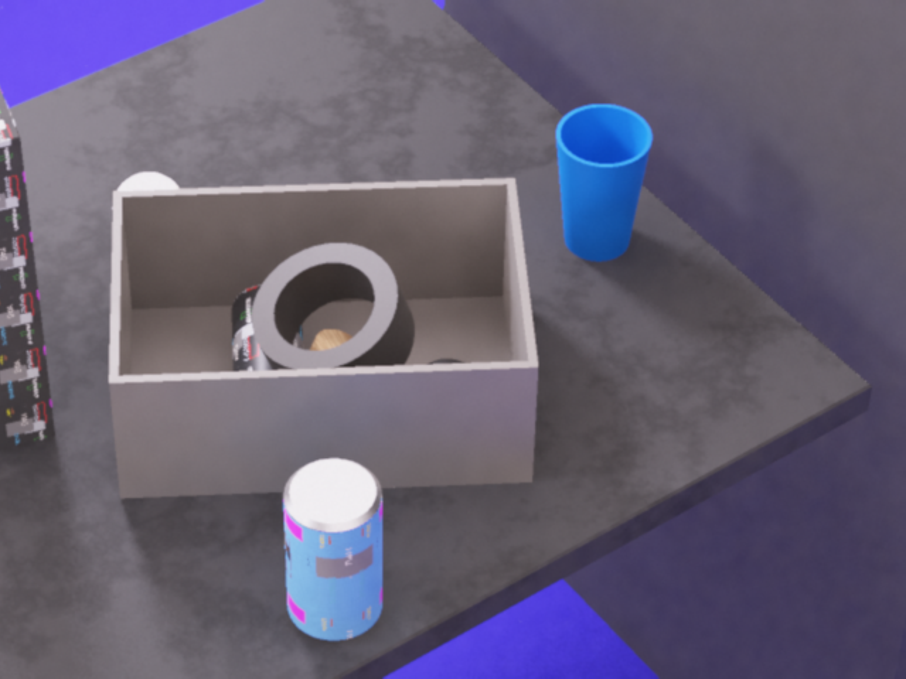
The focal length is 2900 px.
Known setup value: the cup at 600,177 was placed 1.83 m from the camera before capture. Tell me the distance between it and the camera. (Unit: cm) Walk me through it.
Depth = 183.0 cm (as stated)
Answer: 183.0 cm
